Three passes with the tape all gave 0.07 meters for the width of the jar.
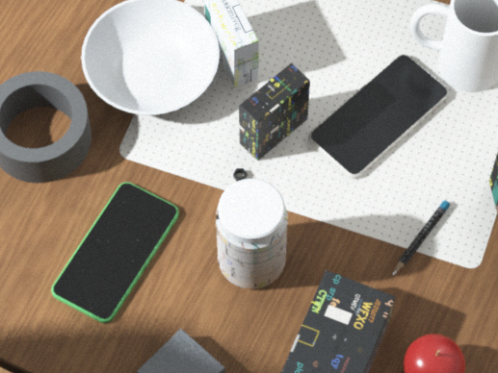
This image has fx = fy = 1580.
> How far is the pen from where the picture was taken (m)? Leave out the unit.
1.7
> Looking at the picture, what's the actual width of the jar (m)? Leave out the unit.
0.07
